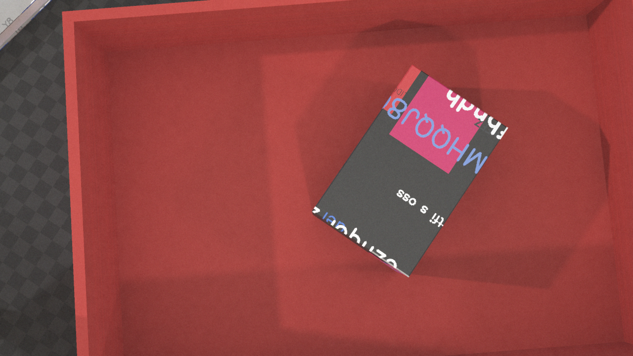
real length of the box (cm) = 12
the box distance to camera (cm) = 44
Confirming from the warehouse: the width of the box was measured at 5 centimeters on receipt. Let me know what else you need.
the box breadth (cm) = 5
